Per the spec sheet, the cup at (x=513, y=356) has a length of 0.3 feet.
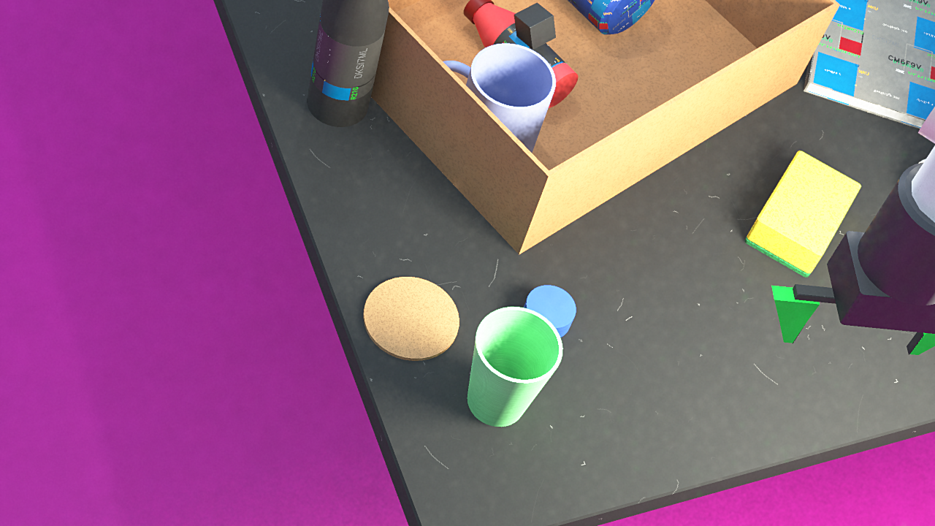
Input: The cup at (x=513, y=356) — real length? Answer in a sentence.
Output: The true length of the cup at (x=513, y=356), not its pixel size, is 0.3 feet.
